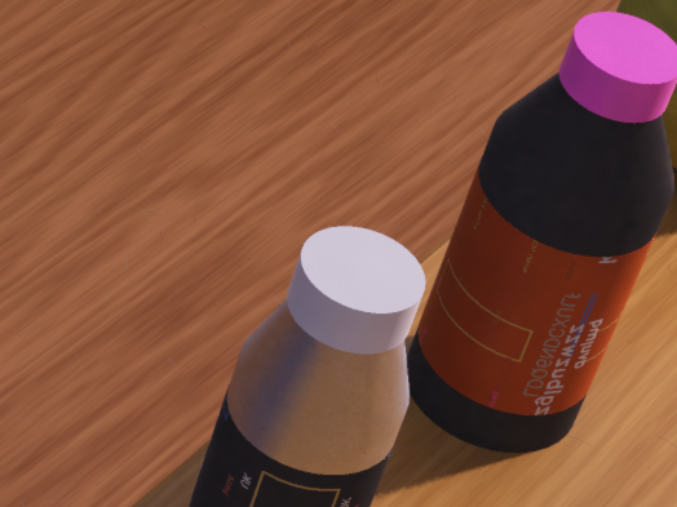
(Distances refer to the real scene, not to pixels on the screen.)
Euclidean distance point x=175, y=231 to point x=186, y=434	7.7 inches
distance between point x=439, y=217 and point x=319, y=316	57.3 inches
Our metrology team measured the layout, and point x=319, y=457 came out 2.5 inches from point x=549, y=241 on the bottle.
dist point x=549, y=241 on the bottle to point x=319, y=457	2.5 inches
